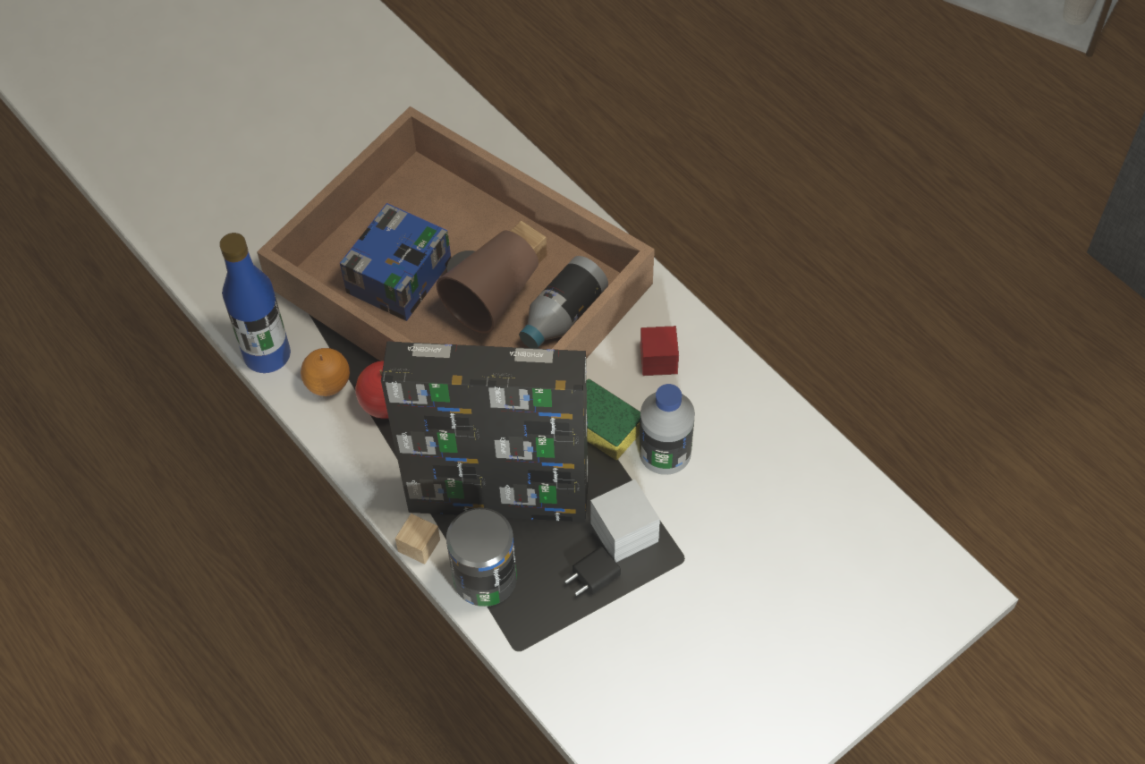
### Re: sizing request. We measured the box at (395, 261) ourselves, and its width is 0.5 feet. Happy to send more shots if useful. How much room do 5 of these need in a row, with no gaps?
2.5 feet

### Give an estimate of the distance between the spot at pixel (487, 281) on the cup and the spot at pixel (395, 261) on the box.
0.6 feet

